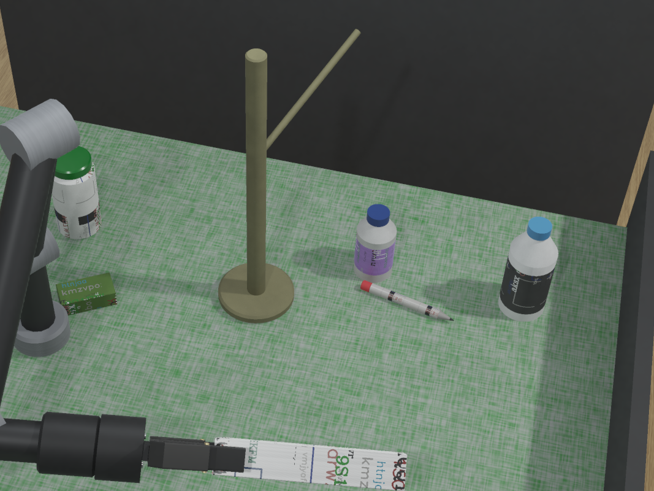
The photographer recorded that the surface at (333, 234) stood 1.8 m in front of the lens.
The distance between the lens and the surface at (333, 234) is 1.8 m.
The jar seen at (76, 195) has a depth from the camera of 1.7 m.
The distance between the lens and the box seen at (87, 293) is 1.66 m.
